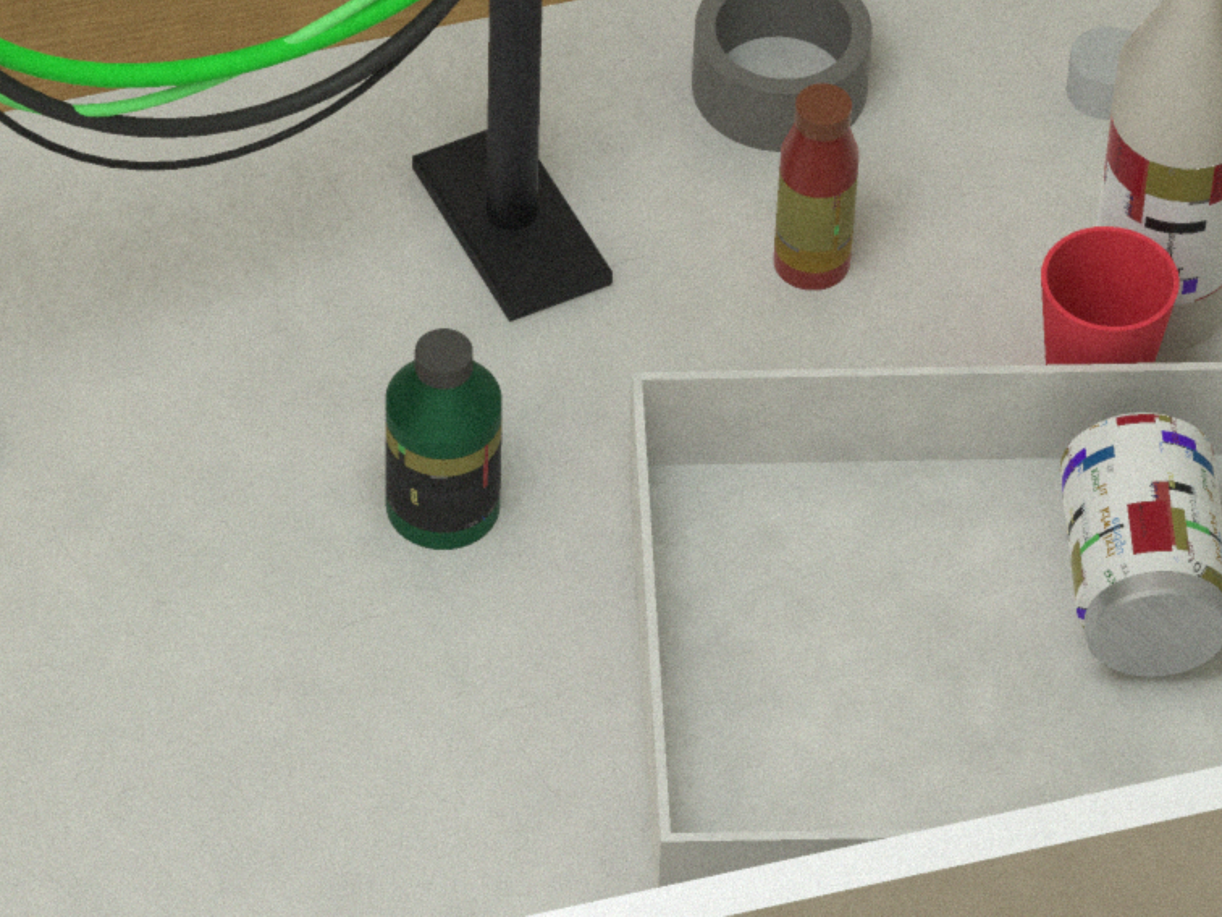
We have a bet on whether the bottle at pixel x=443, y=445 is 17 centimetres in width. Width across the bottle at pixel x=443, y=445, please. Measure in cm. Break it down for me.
Depth ~ 318.5 cm
Opposite edges: (385, 439), (500, 439)
Size in the image = 500 - 385 = 115 px
Focal length ~ 6120 px
Real size = depth * size in the image / focal length = 318.5 * 115 / 6120 = 6.0 cm
